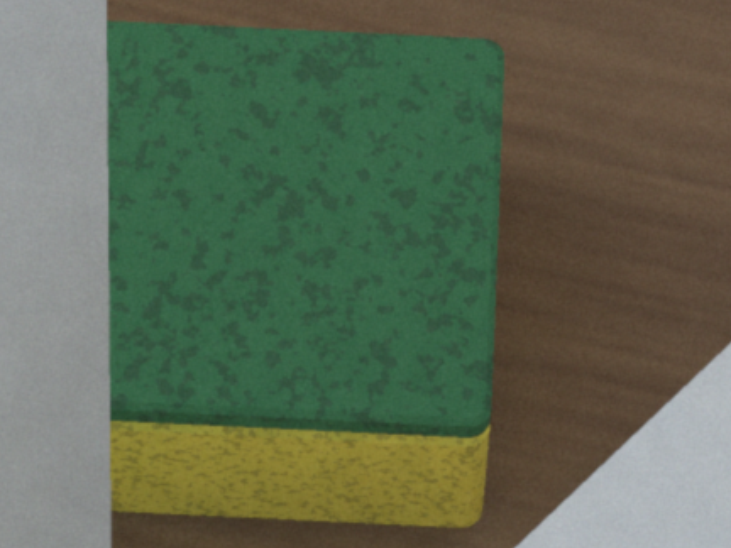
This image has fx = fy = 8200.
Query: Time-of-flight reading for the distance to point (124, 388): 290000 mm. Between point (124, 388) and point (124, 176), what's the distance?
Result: 35 mm
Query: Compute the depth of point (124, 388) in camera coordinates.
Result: About 1205 mm, going by the photo. Is 290000 mm a typo?
